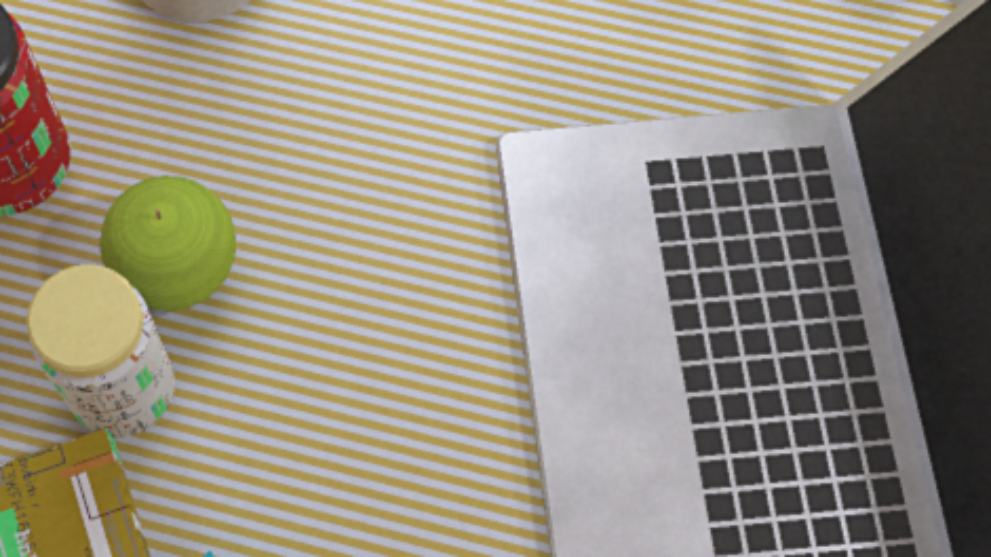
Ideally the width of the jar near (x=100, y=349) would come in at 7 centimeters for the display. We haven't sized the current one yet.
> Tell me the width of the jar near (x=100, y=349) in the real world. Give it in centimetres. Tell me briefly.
Maybe 6 centimeters.
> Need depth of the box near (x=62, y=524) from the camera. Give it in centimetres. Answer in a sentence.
The box near (x=62, y=524) sits about 83.3 centimeters away.
